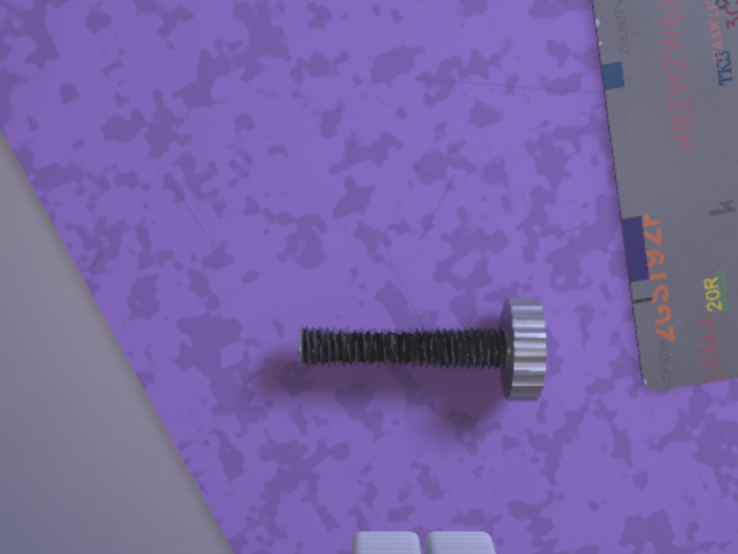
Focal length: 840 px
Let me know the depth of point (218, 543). 17.4cm
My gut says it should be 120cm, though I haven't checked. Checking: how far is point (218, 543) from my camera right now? 17.4cm
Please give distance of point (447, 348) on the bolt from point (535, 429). 3cm
